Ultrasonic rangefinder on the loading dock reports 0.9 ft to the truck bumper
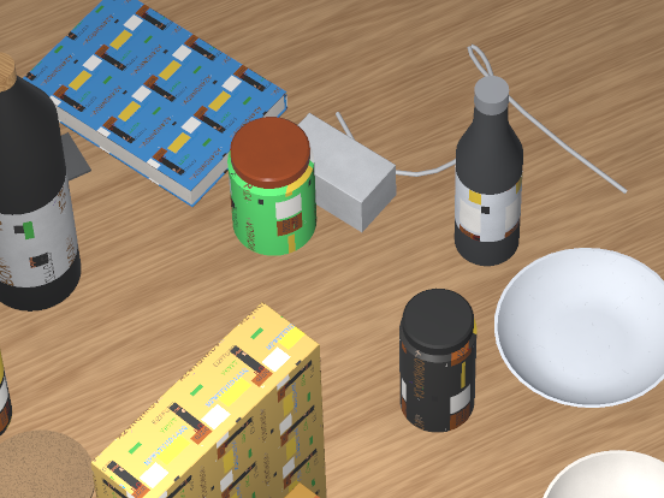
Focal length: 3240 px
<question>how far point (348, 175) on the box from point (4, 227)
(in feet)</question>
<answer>1.1 ft</answer>
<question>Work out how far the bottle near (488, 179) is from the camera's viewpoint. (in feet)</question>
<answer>9.4 ft</answer>
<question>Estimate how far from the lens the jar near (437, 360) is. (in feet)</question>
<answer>9.1 ft</answer>
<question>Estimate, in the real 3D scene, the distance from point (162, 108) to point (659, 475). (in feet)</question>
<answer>2 ft</answer>
